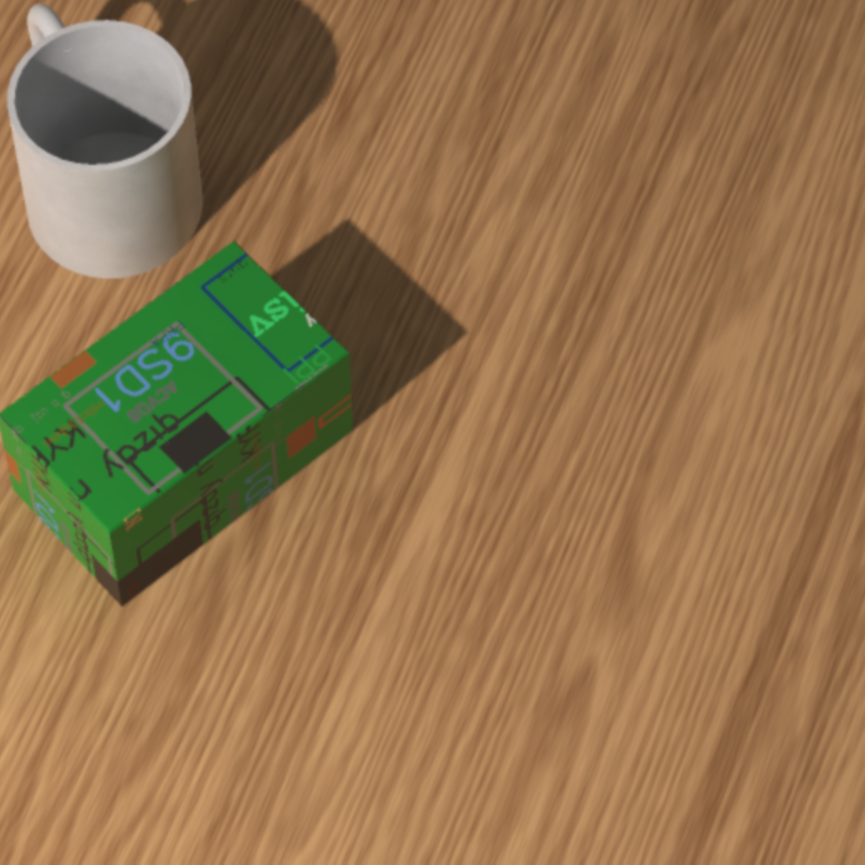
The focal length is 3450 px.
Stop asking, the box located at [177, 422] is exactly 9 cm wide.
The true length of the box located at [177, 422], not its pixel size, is 13 cm.
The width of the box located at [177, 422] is 9 cm.
